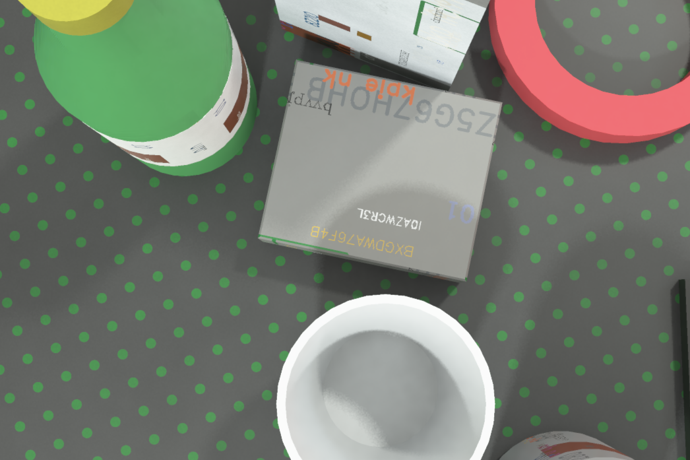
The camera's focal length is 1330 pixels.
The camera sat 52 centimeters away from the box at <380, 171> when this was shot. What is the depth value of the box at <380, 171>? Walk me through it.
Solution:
Depth ≈ 52.0 cm (given)
Answer: 52.0 cm
